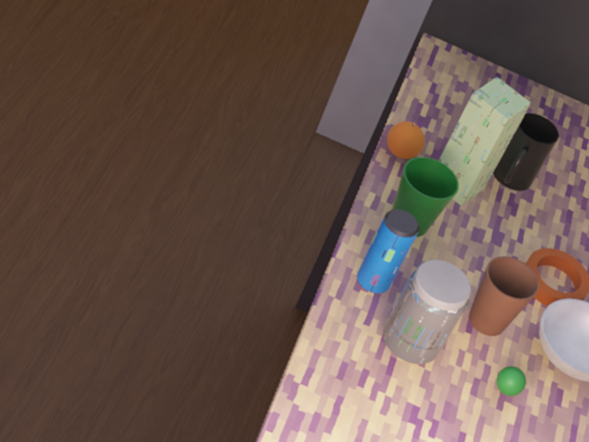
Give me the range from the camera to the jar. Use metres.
Approx. 1.81 metres

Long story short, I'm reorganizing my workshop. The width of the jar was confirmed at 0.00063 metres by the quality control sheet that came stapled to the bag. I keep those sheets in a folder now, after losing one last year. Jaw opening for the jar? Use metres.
That 0.00063 metres doesn't fit this picture. I'd estimate 0.09 metres.

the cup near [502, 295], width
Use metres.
Approx. 0.07 metres

